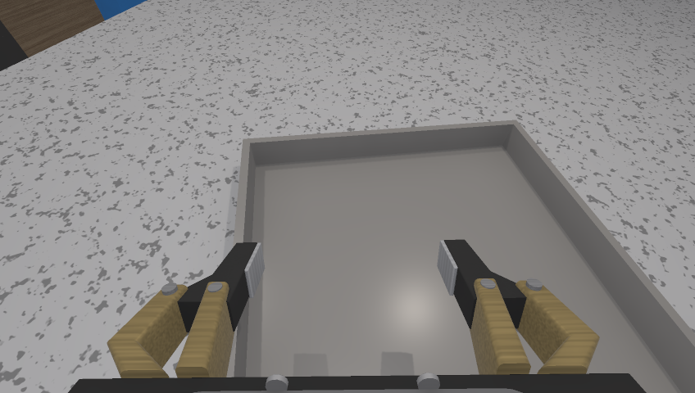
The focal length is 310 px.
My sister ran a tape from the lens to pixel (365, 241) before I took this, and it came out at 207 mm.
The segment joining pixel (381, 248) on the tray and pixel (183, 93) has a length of 260 mm.
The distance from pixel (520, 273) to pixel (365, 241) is 98 mm.
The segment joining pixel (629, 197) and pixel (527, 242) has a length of 110 mm.
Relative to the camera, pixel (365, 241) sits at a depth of 207 mm.
